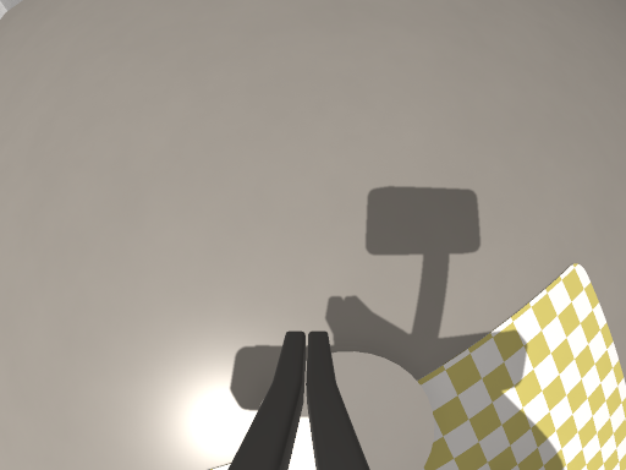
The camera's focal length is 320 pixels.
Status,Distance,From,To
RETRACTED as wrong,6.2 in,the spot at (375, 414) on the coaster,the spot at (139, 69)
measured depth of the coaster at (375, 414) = 5.7 in
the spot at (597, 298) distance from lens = 6.4 in
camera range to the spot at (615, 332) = 6.1 in
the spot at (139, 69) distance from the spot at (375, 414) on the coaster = 12.7 in
